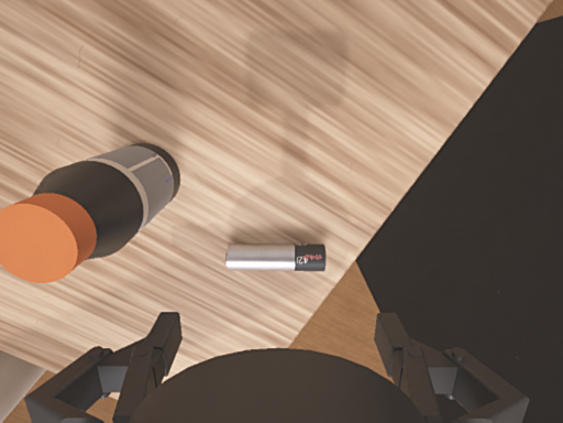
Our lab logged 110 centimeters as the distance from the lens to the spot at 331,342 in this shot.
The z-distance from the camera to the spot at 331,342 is 110 centimeters.
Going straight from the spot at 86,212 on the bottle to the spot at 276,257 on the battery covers 10 centimeters.
